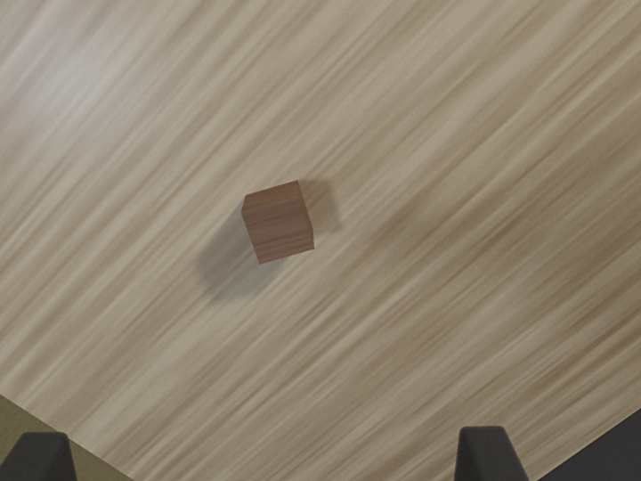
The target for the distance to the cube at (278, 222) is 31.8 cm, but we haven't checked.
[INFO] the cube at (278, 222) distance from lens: 22 cm
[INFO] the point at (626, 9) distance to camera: 21.7 cm
